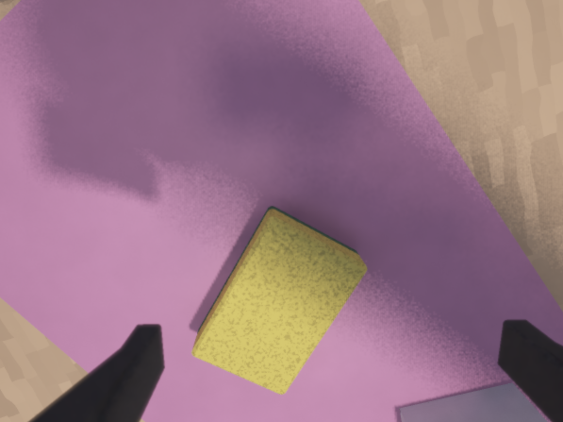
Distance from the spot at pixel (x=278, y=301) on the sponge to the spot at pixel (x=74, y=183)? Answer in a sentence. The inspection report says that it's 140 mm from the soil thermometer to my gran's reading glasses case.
I get 130 mm.
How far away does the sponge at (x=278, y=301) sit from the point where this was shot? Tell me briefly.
Roughly 206 mm.
